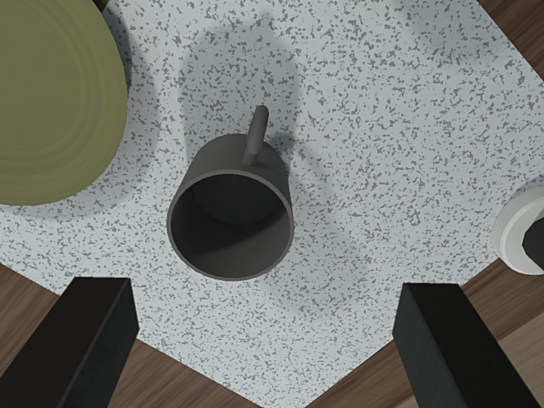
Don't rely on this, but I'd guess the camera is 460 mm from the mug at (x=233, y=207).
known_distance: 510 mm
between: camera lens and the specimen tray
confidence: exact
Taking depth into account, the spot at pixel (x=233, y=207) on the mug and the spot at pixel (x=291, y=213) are 104 mm apart.
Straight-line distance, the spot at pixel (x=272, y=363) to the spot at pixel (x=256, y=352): 26 mm.
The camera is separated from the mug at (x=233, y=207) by 359 mm.
